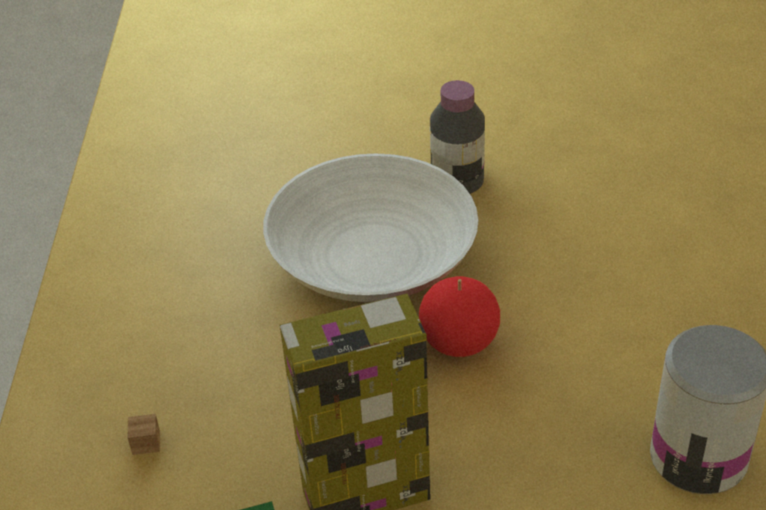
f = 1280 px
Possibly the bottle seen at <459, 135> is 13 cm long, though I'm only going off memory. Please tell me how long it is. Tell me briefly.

Looks like 9.1 cm.

